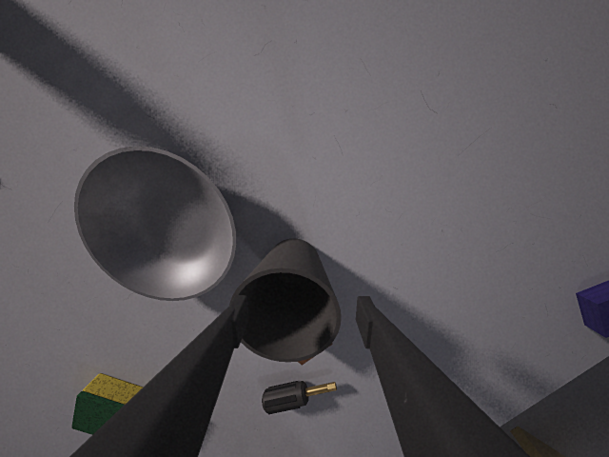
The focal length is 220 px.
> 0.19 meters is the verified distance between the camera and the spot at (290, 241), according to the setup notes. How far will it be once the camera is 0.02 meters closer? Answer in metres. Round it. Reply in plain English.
Going by the figure you gave, it's 0.17 meters.
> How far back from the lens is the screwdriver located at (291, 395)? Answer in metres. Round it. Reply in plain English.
The camera is 0.24 meters from the screwdriver located at (291, 395).
